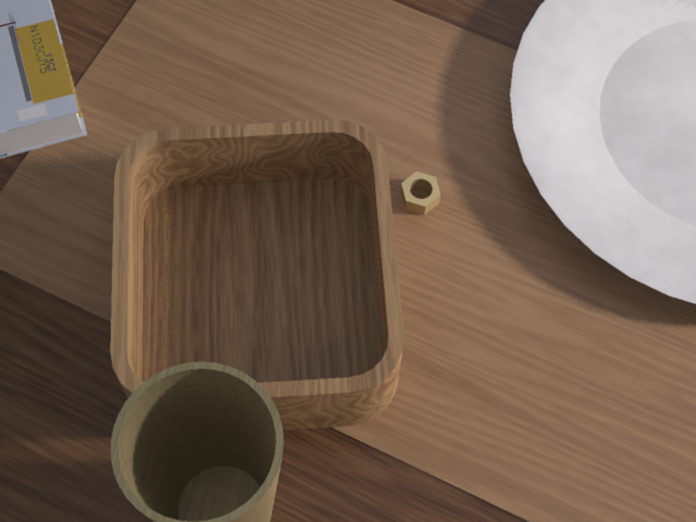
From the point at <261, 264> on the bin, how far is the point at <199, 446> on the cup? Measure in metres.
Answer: Roughly 0.114 metres.
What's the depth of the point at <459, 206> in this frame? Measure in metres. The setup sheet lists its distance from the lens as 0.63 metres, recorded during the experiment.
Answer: 0.63 metres.
